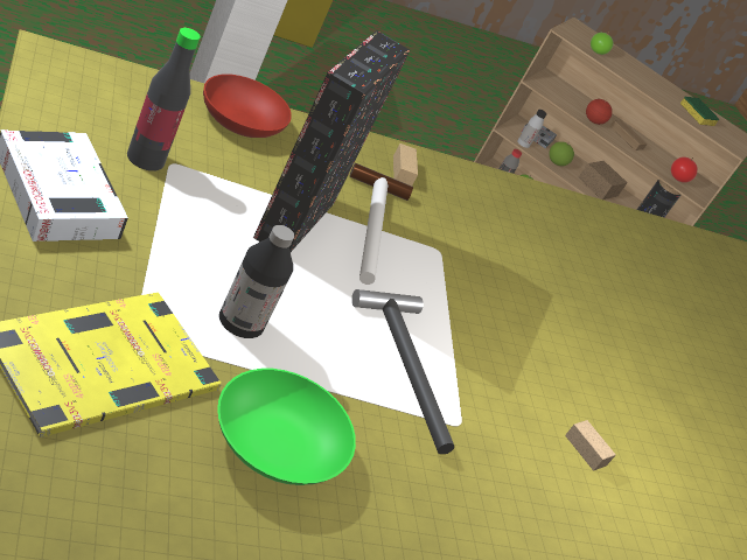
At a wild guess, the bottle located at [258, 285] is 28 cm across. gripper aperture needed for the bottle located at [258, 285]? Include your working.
Distance ≈ 144.0 cm
Opposite edges: (238, 270), (282, 291)
Span in pixels = sqrt((282 - 238)^2 + (291 - 270)^2) = 49 px
Focal length ≈ 1090 px
Physical span = distance * span in pixels / focal length = 144.0 * 49 / 1090 = 6.5 cm
